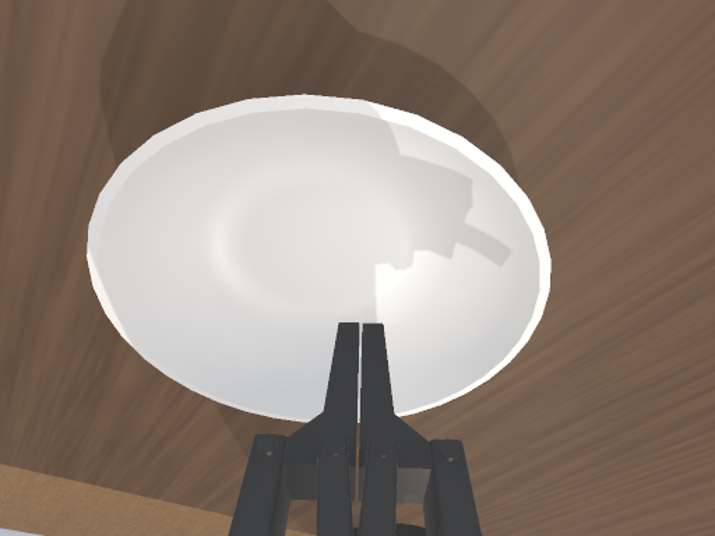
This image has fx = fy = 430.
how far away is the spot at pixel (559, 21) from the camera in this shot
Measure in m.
0.112 m
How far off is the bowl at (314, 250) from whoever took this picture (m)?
0.16 m
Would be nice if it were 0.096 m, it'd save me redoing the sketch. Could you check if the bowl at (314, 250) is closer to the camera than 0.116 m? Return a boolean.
false
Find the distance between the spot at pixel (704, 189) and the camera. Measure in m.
0.145 m
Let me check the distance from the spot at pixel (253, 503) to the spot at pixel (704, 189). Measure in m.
0.168 m
